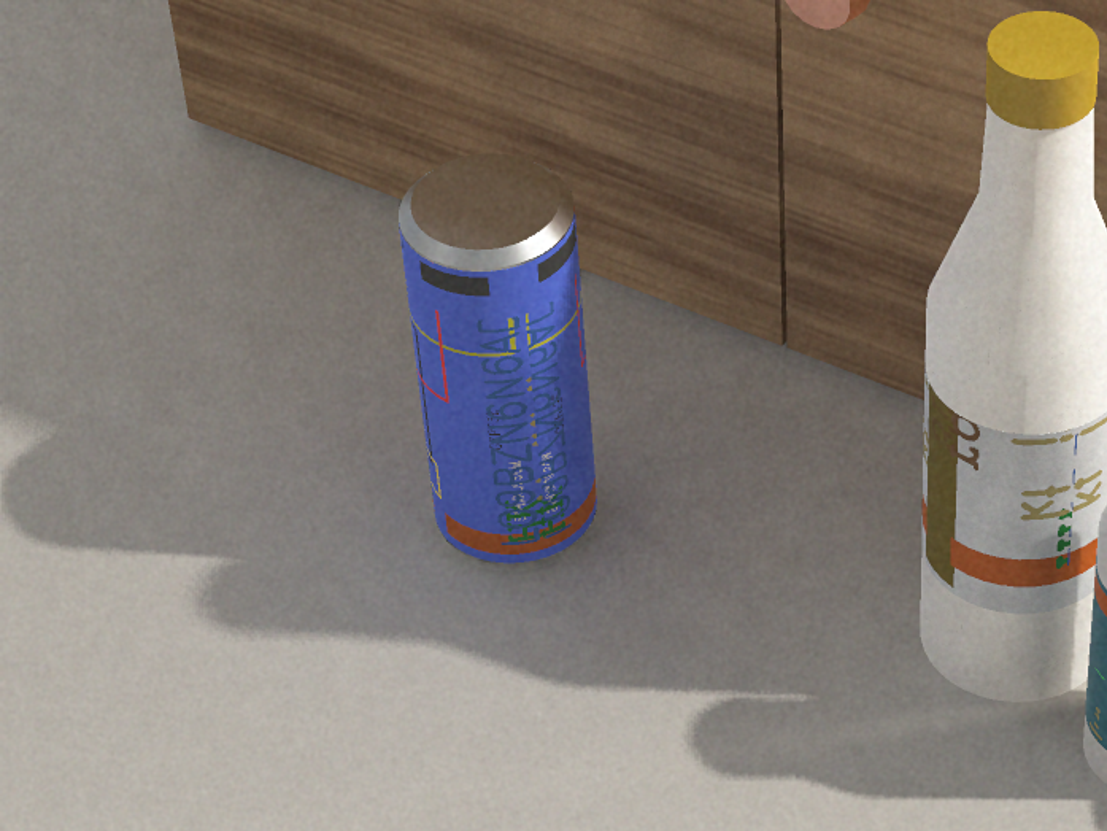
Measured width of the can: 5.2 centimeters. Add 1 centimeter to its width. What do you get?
6.2 centimeters.
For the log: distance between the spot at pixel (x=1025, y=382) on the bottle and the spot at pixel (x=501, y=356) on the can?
About 16.9 centimeters.
